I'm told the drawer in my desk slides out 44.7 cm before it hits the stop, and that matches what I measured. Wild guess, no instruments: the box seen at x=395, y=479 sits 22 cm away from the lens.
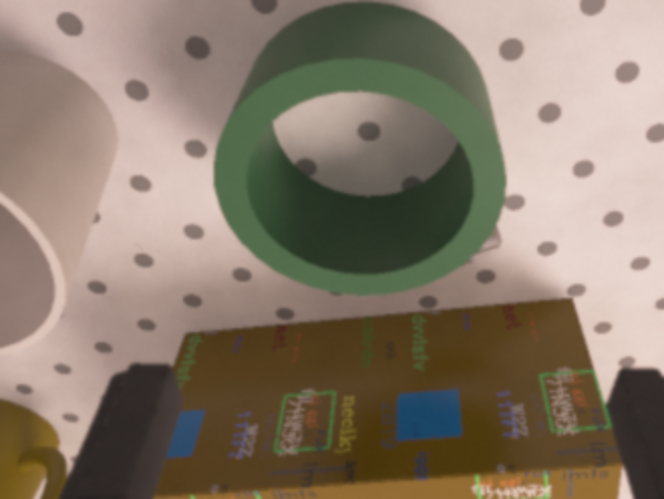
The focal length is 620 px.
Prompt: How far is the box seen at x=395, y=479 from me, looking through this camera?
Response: Somewhere near 25.3 cm.

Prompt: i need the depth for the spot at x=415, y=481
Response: Estimated at 25.2 cm.

